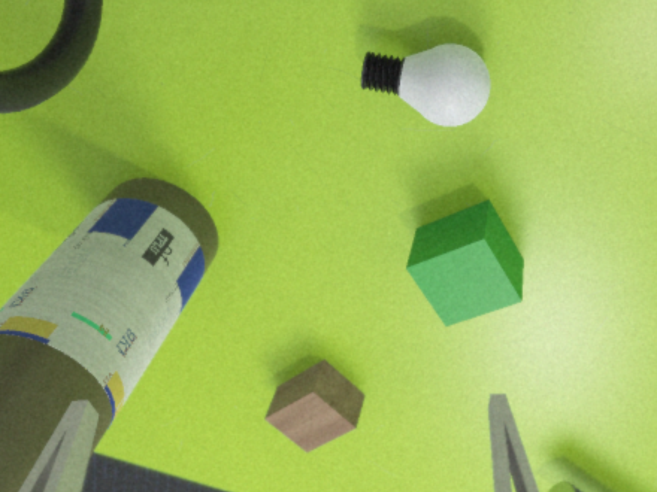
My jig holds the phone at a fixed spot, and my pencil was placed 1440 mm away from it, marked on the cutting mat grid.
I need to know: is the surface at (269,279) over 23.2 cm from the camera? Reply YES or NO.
YES.
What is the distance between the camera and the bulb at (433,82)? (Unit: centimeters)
20.8 cm.
